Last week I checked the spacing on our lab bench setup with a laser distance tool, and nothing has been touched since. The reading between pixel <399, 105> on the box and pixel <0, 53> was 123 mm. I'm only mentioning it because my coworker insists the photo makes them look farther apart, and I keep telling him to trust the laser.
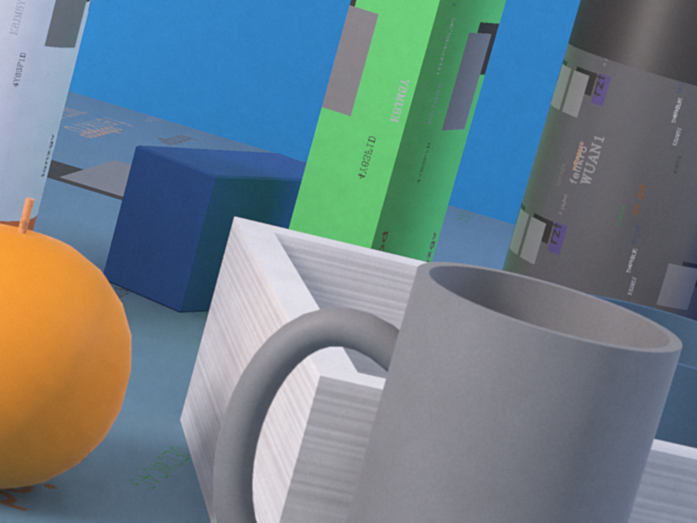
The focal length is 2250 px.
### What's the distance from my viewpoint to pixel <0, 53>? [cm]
60

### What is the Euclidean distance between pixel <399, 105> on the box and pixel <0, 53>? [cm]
12.3

